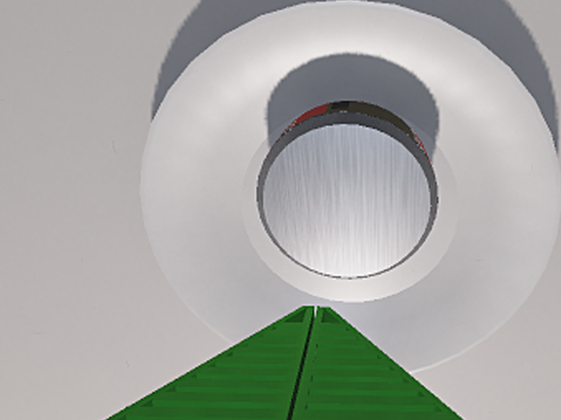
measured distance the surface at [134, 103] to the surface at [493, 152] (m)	0.18
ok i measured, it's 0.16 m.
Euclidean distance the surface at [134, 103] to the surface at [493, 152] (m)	0.16
